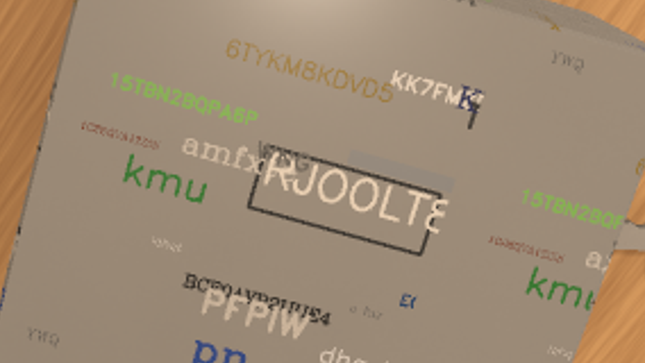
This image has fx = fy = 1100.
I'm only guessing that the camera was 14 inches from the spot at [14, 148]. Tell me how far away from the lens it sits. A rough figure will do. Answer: 10 inches
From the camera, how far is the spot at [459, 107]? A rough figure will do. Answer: 8 inches
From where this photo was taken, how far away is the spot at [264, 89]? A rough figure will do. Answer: 8 inches
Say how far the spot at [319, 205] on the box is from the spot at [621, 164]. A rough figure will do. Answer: 2 inches
